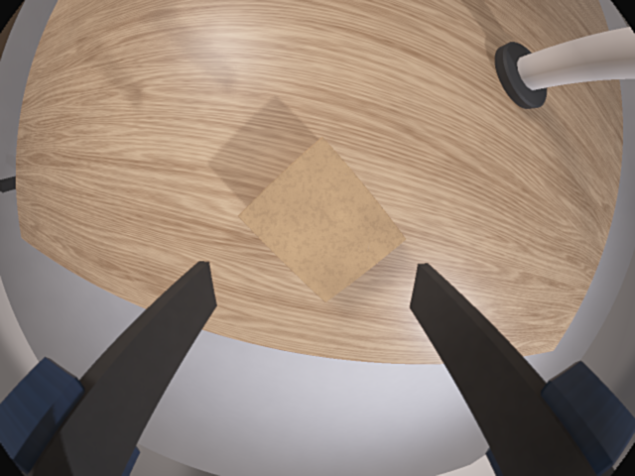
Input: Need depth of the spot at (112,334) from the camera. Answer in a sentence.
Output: The z-distance from the camera to the spot at (112,334) is 111.6 cm.
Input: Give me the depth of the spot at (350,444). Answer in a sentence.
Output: Along the camera's viewing axis, the spot at (350,444) is 151.8 cm out.
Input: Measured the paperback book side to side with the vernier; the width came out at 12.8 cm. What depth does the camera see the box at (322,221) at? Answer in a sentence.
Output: The camera is separated from the box at (322,221) by 18.1 cm.
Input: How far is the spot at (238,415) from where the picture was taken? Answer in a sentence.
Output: The distance from the camera to the spot at (238,415) is 133.2 cm.
